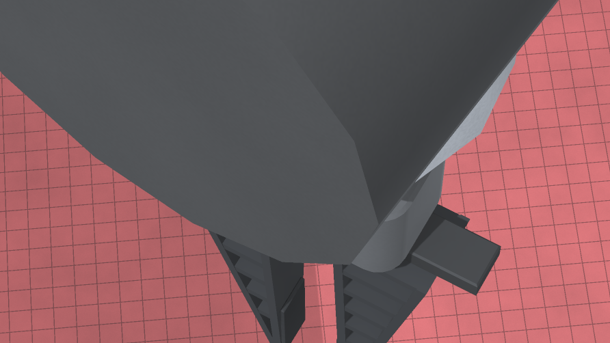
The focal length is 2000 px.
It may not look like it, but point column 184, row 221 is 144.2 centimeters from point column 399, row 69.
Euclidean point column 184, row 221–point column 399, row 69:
144.2 centimeters
